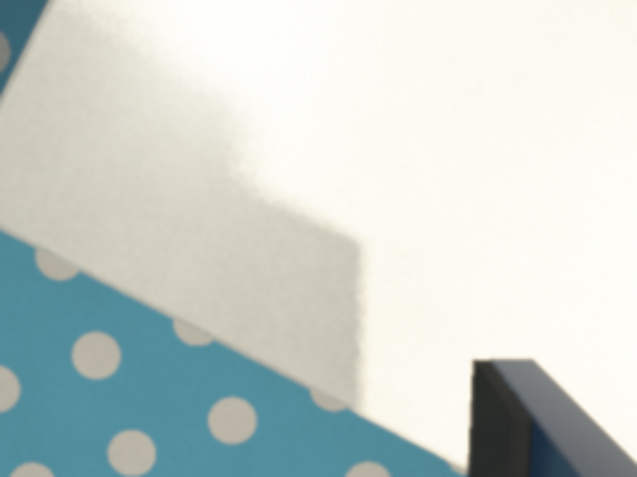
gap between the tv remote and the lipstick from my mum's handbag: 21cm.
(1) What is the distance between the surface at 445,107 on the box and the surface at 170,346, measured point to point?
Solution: 8.6cm
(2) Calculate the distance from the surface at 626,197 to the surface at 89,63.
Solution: 7.2cm
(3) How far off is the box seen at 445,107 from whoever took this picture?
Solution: 14.5cm
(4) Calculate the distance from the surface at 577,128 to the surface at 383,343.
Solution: 3.8cm
